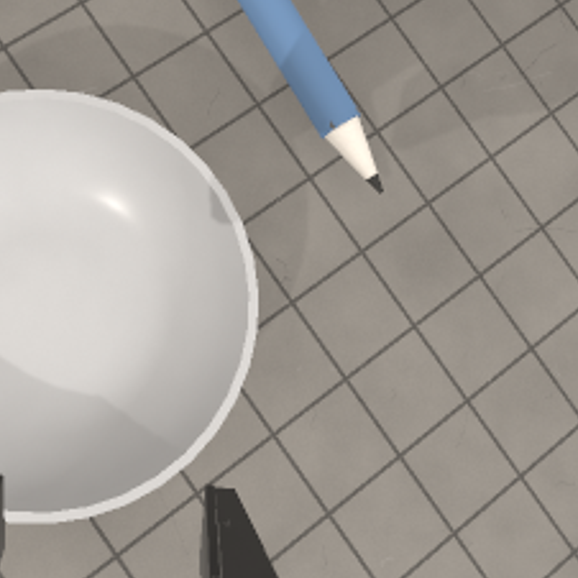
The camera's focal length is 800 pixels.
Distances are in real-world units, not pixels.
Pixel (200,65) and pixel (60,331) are 110 millimetres apart.
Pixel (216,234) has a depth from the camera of 257 millimetres.
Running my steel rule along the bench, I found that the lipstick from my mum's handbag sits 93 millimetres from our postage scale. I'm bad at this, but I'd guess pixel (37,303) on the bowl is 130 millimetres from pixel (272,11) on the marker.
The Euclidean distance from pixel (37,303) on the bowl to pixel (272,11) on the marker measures 132 millimetres.
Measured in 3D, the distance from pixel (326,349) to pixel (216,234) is 63 millimetres.
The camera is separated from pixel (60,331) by 259 millimetres.
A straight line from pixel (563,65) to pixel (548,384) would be 127 millimetres long.
